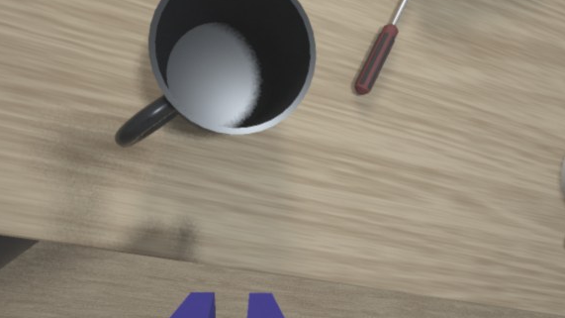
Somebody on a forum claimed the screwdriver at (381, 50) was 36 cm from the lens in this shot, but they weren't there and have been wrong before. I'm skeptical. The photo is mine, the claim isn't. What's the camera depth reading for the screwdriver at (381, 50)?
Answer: 28.1 cm
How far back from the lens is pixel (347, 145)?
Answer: 29.4 cm
